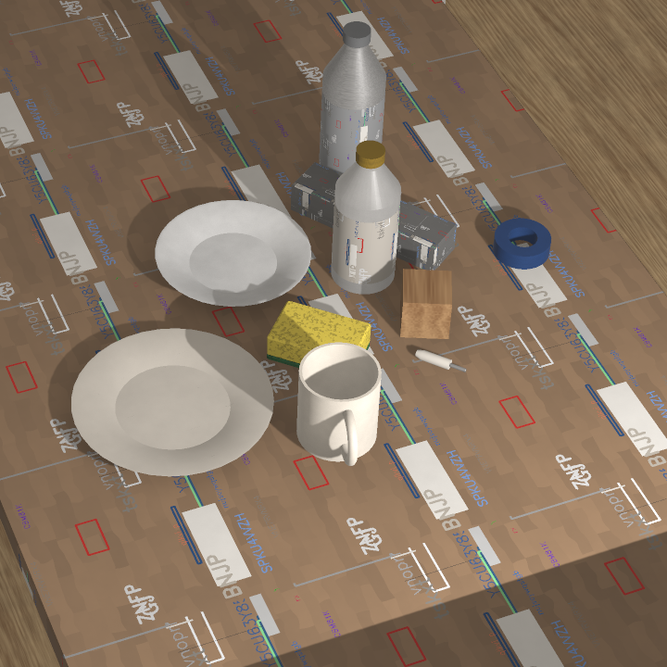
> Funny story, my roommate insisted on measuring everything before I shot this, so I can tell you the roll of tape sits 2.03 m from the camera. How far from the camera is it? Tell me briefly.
It's 2.03 m.
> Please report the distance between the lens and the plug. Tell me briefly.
That's 1.94 m.
